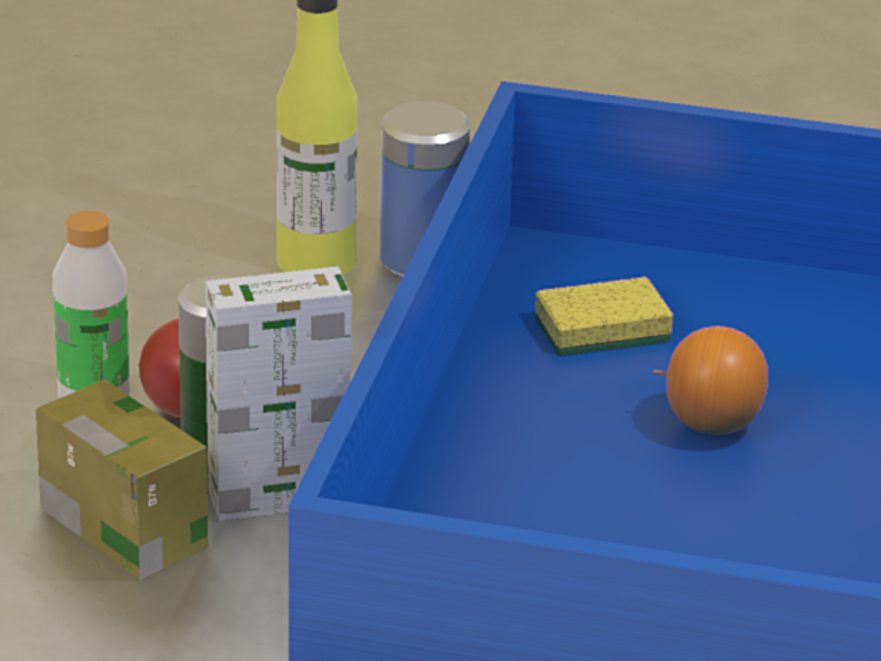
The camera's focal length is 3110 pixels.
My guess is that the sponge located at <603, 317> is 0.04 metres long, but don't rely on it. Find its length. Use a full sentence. The span of the sponge located at <603, 317> along its longest direction is 0.09 metres.
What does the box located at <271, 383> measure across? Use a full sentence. The true width of the box located at <271, 383> is 0.09 metres.
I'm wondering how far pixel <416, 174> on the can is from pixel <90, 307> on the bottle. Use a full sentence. The straight-line distance between pixel <90, 307> on the bottle and pixel <416, 174> on the can is 0.29 metres.
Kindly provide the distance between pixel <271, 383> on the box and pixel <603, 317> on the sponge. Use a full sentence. The 3D distance between pixel <271, 383> on the box and pixel <603, 317> on the sponge comes to 0.33 metres.
